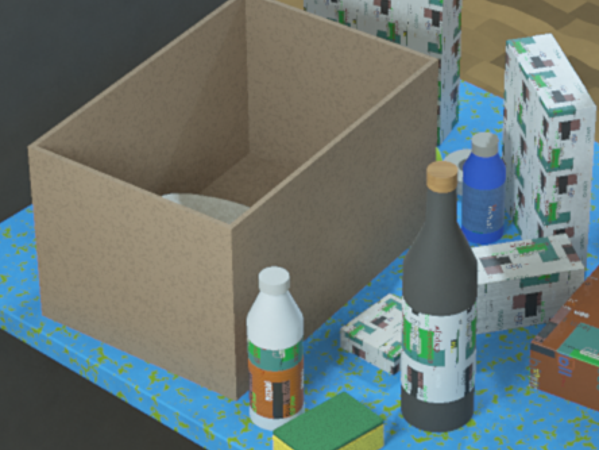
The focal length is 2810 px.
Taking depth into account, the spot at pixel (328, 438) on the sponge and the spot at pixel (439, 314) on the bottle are 17 centimeters apart.
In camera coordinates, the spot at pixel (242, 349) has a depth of 289 centimeters.
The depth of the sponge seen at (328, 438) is 281 centimeters.
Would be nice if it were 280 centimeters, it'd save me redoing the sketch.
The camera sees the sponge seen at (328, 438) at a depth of 281 centimeters.
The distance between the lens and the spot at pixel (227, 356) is 289 centimeters.
